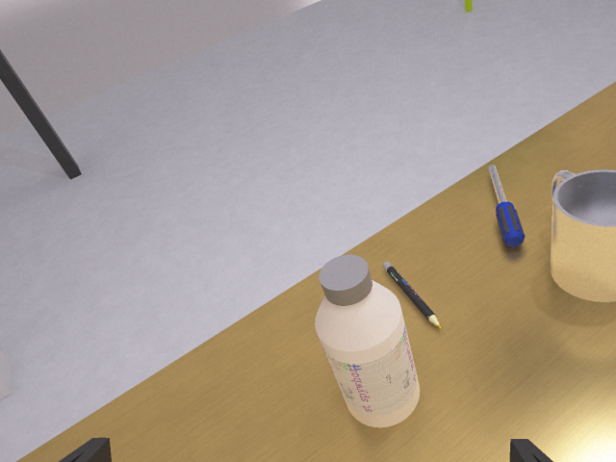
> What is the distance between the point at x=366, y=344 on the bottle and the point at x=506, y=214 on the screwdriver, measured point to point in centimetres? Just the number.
23.7
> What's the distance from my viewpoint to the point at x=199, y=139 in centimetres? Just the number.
283.6
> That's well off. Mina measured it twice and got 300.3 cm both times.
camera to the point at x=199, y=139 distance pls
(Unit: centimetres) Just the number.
300.3
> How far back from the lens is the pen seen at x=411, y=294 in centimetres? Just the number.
43.2
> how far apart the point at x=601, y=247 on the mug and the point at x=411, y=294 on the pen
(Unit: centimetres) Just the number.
16.1
